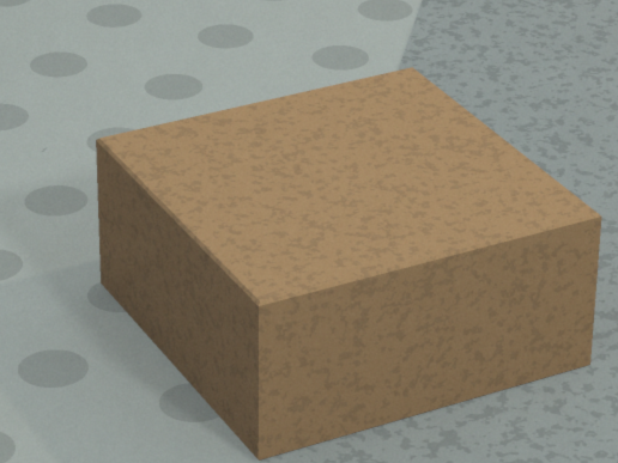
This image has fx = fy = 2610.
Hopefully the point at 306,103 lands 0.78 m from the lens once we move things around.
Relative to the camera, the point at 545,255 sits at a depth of 0.693 m.
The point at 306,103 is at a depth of 0.751 m.
